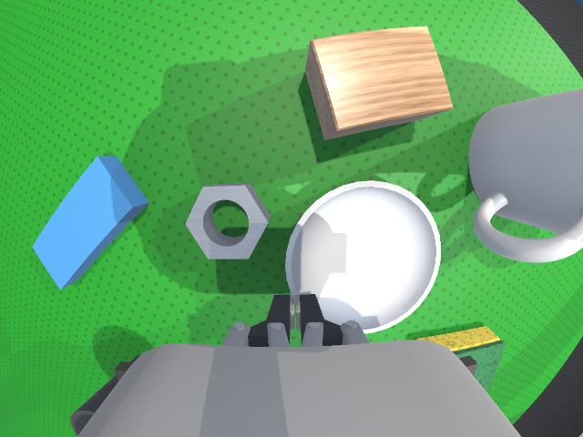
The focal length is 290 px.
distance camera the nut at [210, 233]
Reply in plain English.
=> The z-distance from the camera to the nut at [210, 233] is 155 mm.
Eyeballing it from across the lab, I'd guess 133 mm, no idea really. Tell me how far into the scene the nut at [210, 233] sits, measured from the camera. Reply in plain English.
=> Measured from the camera, the nut at [210, 233] is 155 mm away.
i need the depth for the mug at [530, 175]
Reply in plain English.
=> The camera depth at the mug at [530, 175] is 107 mm.
